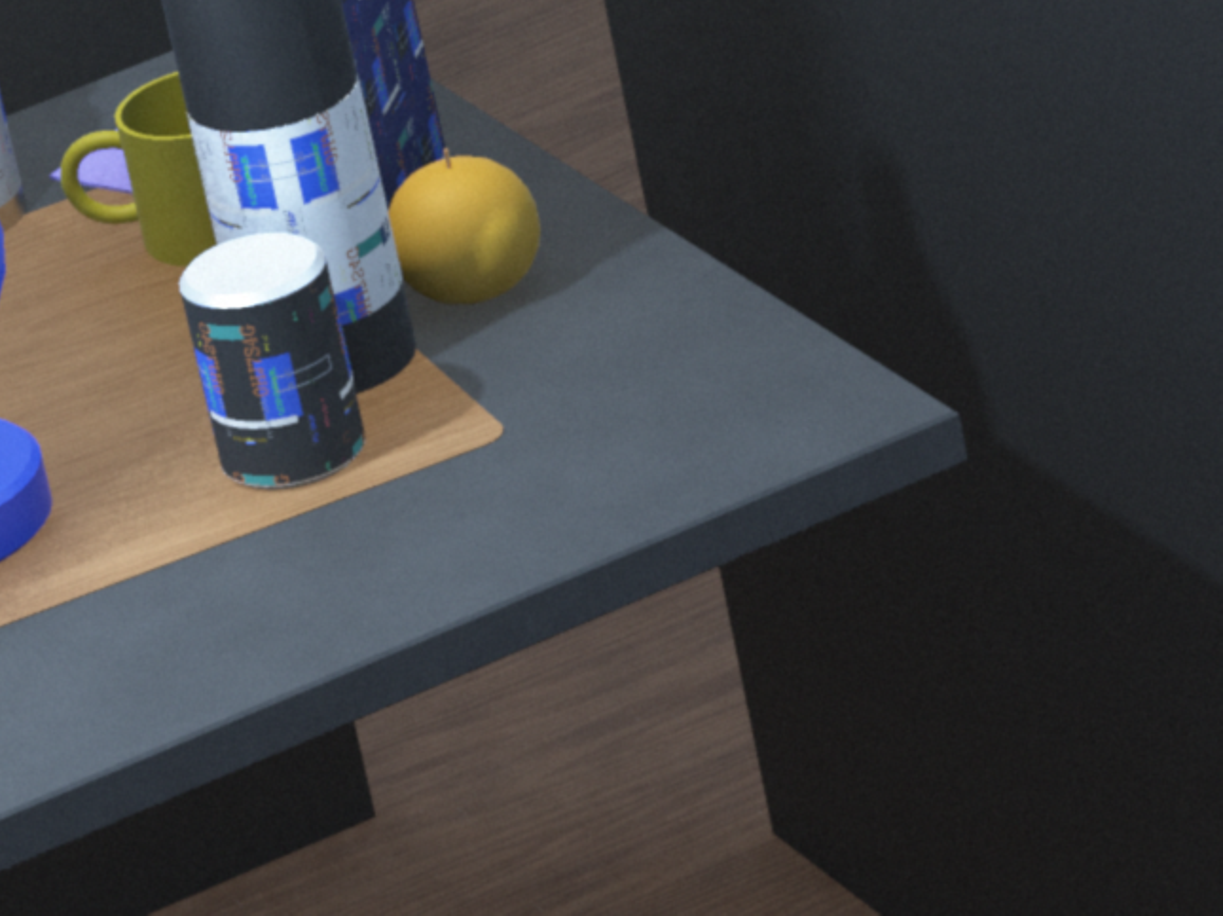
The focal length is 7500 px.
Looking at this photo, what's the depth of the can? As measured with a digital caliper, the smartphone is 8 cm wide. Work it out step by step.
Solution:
Real span ≈ 7.2 cm
Endpoints: (201, 377), (344, 345)
Span in pixels = sqrt((344 - 201)^2 + (377 - 345)^2) = 147 px
Depth = focal length * real span / span in pixels = 7500 * 7.2 / 147 = 367.3 cm
